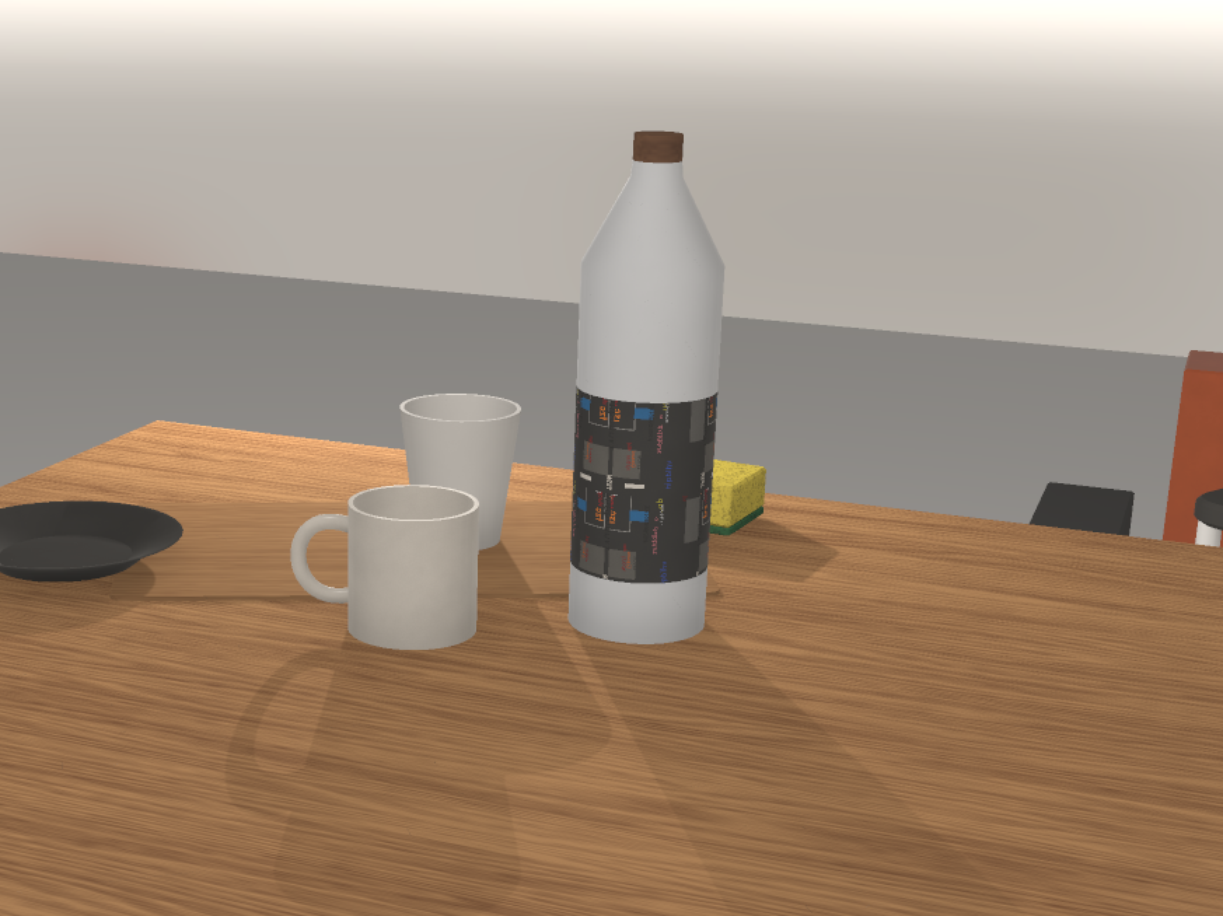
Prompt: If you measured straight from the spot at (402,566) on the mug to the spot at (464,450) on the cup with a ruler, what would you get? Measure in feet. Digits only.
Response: 0.6

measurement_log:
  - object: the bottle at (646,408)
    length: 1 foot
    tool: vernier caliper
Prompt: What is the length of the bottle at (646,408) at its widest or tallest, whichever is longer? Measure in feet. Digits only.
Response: 1

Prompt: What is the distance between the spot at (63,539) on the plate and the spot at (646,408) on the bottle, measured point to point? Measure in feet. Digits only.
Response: 1.4

